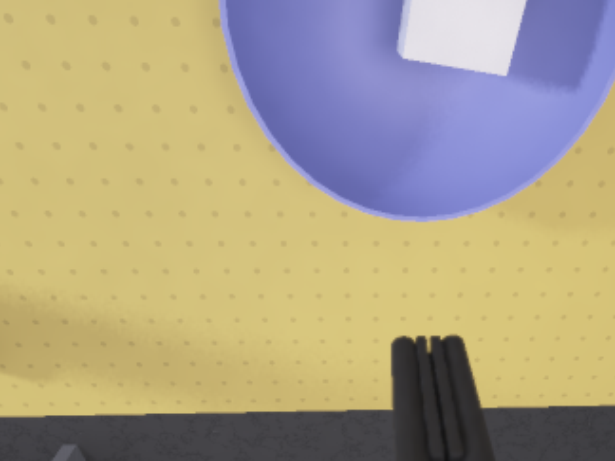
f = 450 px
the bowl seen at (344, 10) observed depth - 0.27 m
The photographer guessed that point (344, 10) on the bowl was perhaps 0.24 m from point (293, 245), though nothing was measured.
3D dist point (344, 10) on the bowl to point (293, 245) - 0.15 m
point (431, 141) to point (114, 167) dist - 0.2 m
